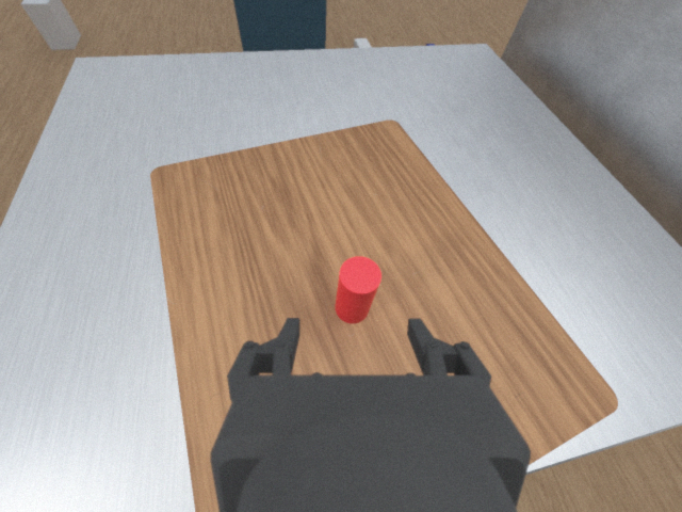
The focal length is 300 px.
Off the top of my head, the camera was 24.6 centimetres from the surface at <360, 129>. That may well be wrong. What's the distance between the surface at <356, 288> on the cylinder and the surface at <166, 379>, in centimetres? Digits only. 18.9
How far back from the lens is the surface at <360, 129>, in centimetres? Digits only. 47.6
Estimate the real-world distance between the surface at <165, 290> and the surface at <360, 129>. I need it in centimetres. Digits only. 35.8
